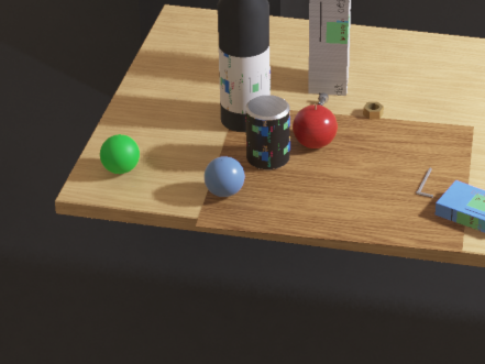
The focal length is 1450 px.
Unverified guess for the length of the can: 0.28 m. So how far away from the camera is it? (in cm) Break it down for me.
True size ≈ 12.7 cm
Edges: (267, 95), (267, 169)
Size in pixels = 169 - 95 = 74 px
Depth = focal length × true size / size in pixels = 1450 × 12.7 / 74 = 248.9 cm
